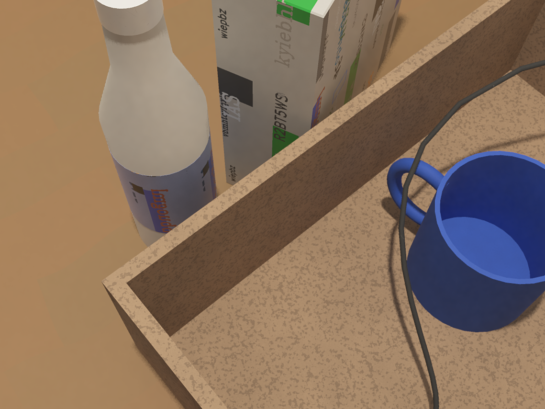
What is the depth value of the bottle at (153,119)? 356 millimeters
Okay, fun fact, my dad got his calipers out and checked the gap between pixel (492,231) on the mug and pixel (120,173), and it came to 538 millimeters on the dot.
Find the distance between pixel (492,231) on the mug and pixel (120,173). 538 millimeters
